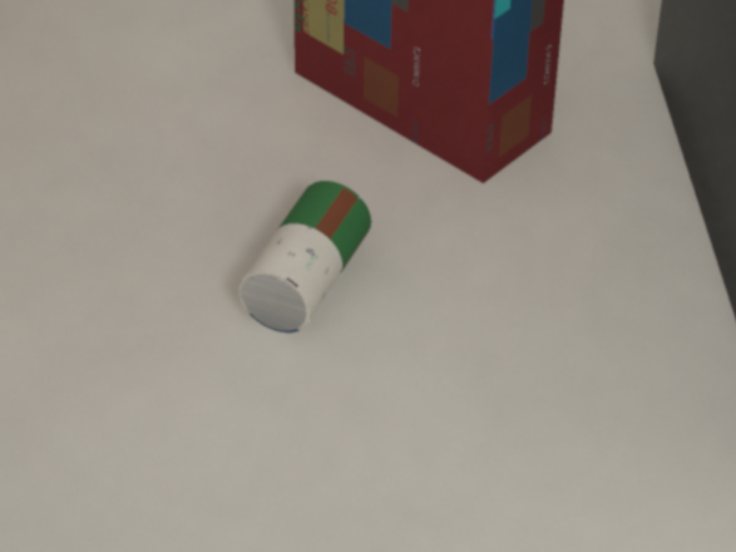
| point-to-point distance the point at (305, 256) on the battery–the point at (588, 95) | 0.157 m. |
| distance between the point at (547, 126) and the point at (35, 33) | 0.2 m. |
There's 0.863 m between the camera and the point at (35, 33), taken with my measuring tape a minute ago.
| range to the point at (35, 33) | 0.863 m. |
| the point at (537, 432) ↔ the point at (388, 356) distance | 0.057 m. |
